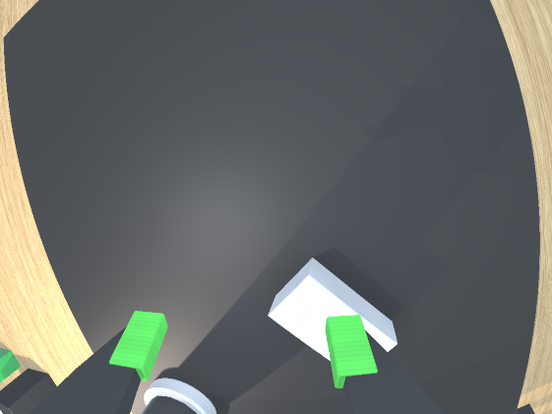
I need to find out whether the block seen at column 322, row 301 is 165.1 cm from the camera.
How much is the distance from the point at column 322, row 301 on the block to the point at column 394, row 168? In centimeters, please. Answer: approx. 10.7 cm
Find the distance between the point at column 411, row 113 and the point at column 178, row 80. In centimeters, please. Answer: approx. 18 cm
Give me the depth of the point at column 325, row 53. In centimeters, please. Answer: approx. 19.8 cm
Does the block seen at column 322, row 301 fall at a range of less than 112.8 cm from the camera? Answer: yep
